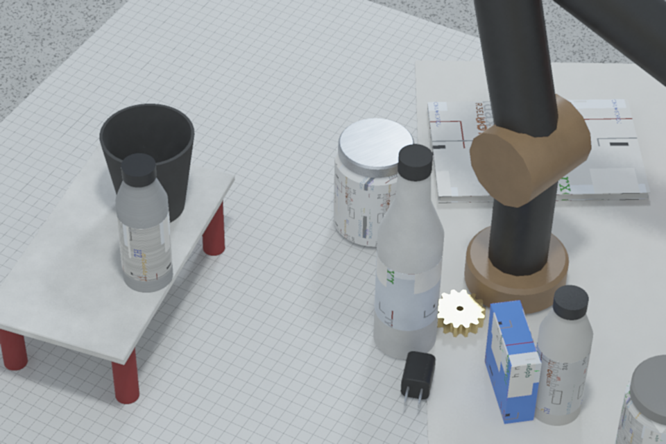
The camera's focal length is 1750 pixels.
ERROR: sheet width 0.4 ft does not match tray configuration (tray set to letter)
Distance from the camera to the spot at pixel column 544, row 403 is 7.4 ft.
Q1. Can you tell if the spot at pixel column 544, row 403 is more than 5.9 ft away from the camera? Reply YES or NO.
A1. YES.

